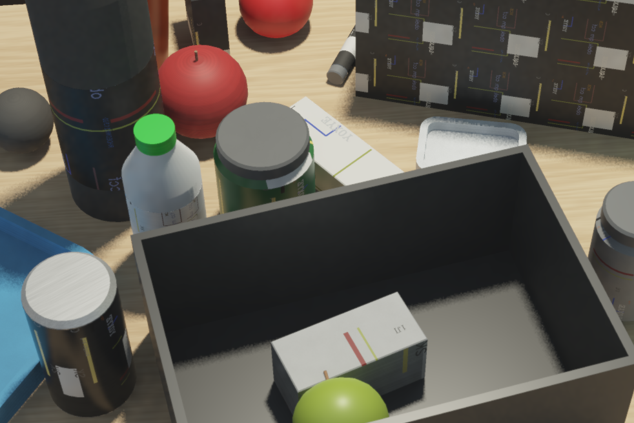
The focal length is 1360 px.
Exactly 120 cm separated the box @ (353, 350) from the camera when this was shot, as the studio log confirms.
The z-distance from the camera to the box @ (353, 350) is 120 cm.
